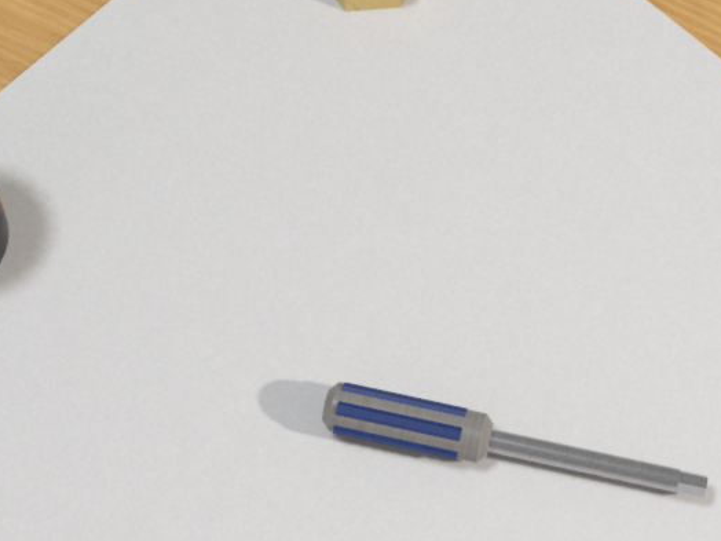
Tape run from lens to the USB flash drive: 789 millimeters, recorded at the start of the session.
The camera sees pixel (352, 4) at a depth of 852 millimeters.
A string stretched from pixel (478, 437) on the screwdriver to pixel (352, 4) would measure 193 millimeters.
